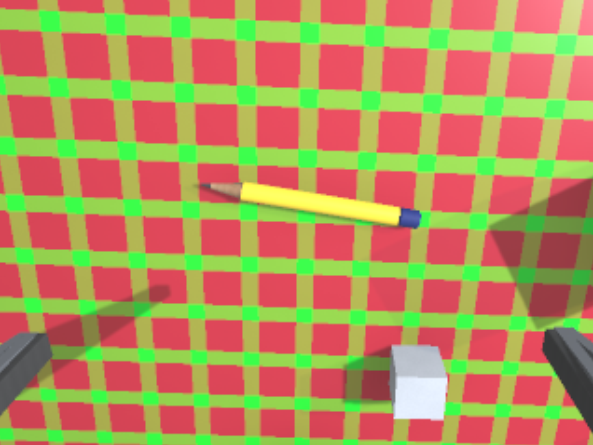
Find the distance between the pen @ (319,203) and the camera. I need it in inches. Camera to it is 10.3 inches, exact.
The answer is 10.3 inches.
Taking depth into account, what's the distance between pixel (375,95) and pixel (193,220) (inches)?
Straight line: 5.3 inches.
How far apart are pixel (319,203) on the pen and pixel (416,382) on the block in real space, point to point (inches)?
Straight line: 4.9 inches.
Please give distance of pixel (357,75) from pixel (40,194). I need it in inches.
It comes to 8 inches.
